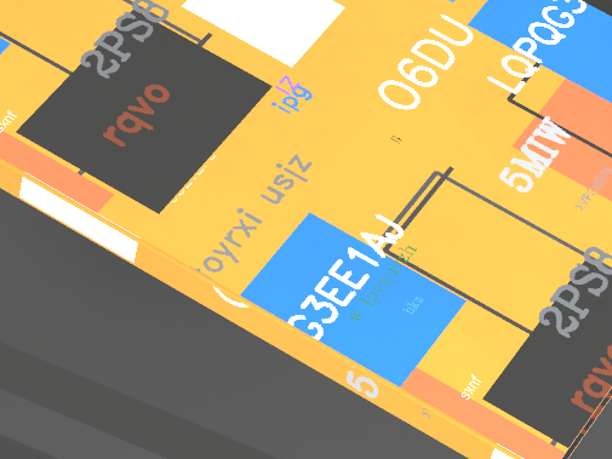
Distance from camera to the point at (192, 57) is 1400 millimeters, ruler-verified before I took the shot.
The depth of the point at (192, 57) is 1400 millimeters.
